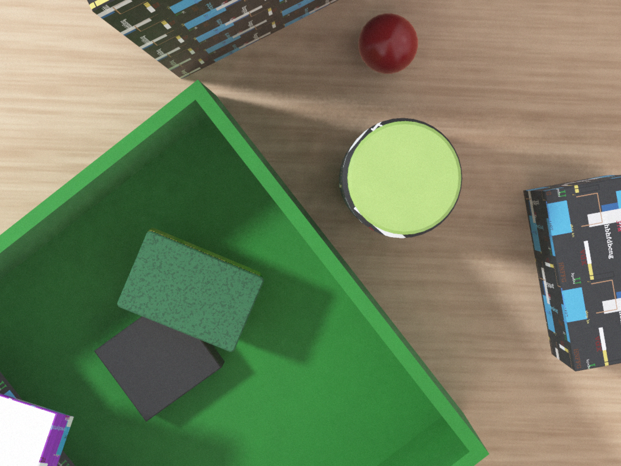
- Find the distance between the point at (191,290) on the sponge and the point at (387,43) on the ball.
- 219mm
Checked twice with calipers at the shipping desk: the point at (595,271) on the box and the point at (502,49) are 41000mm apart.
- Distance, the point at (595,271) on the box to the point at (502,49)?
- 41000mm can't be right. It looks like about 182mm.
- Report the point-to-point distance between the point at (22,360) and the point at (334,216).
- 256mm
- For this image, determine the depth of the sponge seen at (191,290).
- 726mm
